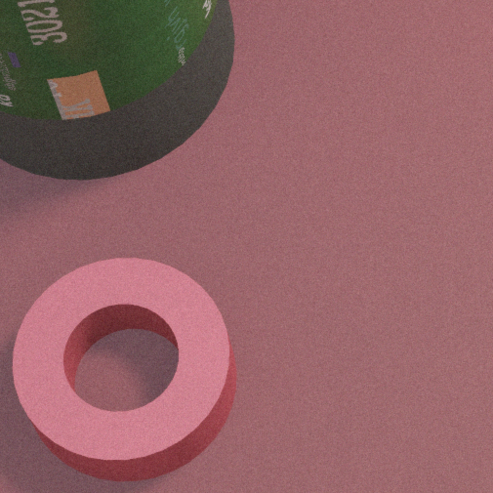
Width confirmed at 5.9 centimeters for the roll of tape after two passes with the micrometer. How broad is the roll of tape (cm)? 5.9 centimeters
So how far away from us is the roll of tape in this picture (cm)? About 70.5 centimeters
